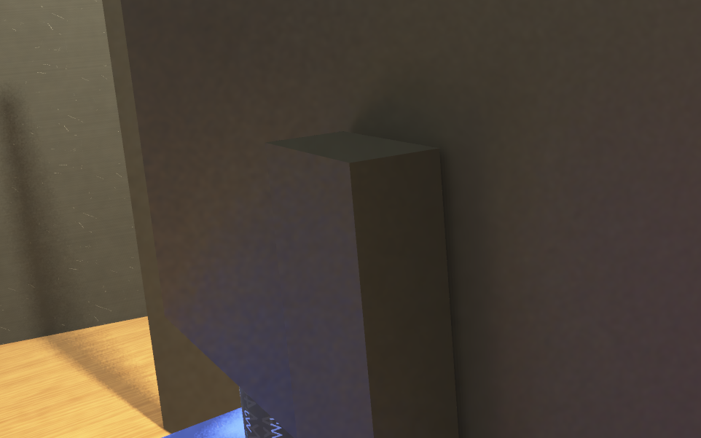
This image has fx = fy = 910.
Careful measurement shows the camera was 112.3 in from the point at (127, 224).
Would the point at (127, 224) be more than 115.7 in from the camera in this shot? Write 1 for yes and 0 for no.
0

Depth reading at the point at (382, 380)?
8.6 in.

